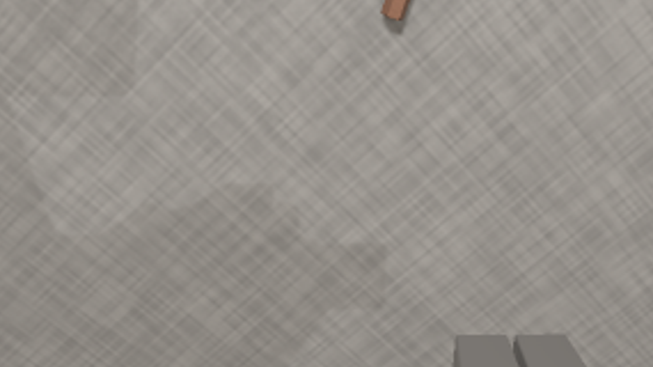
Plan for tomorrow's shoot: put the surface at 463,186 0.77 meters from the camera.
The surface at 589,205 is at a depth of 0.334 meters.
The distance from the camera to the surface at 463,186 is 0.328 meters.
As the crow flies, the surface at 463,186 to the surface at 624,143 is 0.067 meters.
